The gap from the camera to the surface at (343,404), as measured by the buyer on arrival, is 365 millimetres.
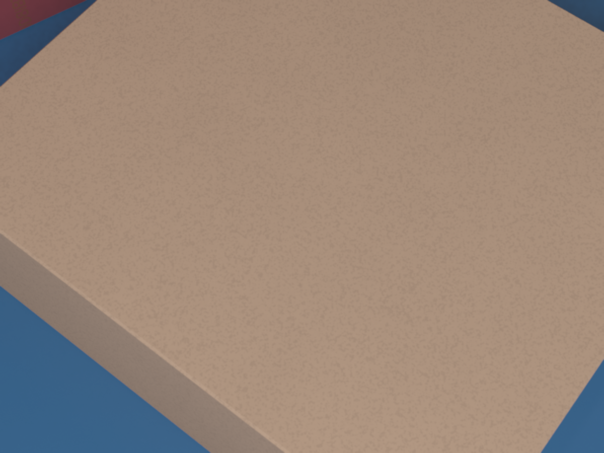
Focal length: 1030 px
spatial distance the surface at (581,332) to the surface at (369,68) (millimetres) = 141
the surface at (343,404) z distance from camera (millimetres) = 365
